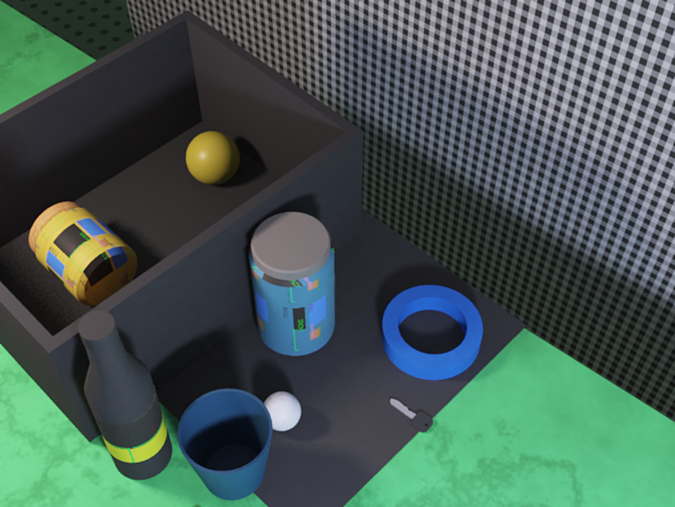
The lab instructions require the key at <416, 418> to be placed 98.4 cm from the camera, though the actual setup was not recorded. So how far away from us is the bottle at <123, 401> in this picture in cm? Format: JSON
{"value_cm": 81.2}
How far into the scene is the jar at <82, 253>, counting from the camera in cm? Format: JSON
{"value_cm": 100.1}
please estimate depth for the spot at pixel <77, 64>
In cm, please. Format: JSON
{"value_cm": 132.5}
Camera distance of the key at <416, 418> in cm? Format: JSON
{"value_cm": 96.2}
